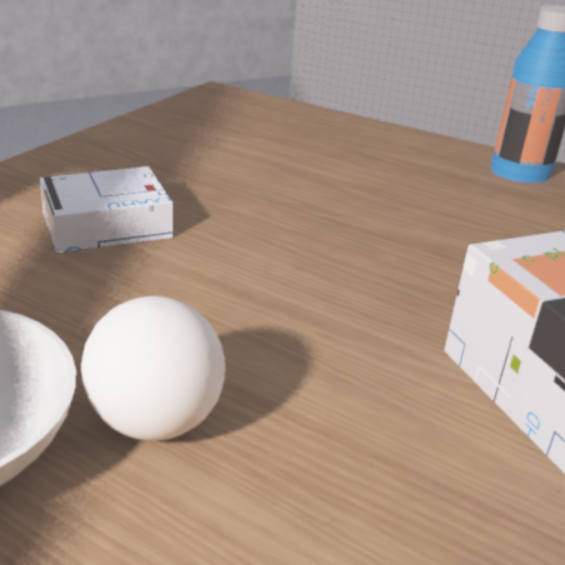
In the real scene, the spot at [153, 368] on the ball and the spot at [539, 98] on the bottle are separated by 0.436m, point to point.
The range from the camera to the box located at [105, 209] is 0.518m.
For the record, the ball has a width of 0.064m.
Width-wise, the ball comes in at 0.064m.
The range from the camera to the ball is 0.329m.
